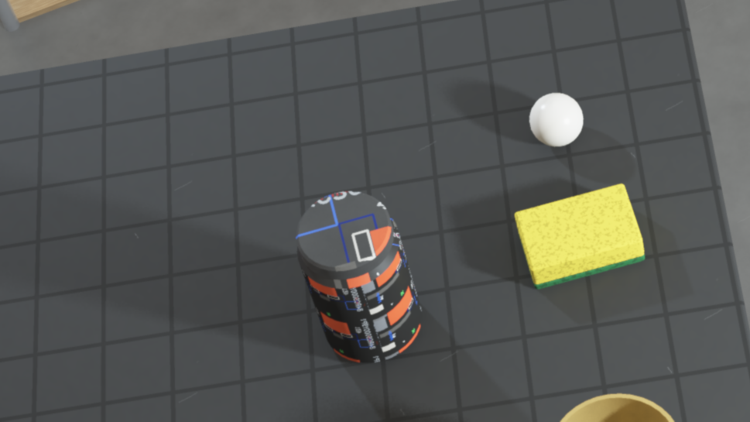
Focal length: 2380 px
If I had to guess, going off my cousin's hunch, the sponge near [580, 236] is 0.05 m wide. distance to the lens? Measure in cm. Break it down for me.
Actual span ≈ 6.1 cm
Endpoints: (569, 197), (590, 274)
Apparent span = √((590 − 569)² + (274 − 197)²) = 80 px
Depth = focal length × actual span ÷ apparent span = 2380 × 6.1 ÷ 80 = 181.5 cm
